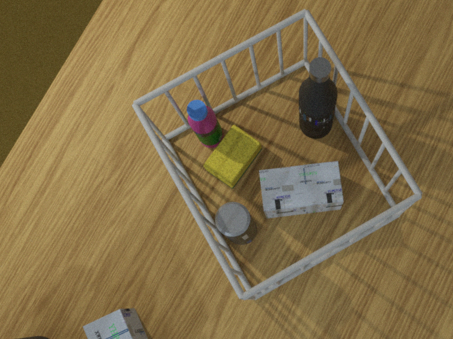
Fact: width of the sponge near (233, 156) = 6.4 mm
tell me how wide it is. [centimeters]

Roughly 6.4 centimetres. The 6.4 mm figure must have the wrong number or unit.

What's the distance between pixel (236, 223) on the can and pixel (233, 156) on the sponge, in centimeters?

~16.4 centimetres

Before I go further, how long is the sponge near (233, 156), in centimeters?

~9.2 centimetres

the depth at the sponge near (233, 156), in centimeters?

~91.3 centimetres

